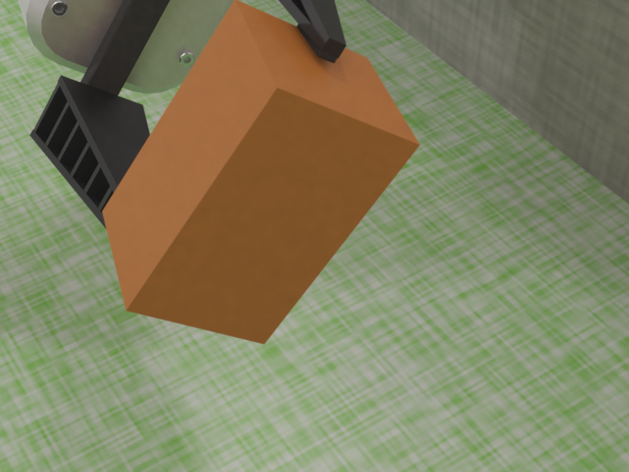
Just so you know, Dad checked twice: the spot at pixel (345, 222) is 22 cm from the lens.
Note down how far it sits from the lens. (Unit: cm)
22 cm
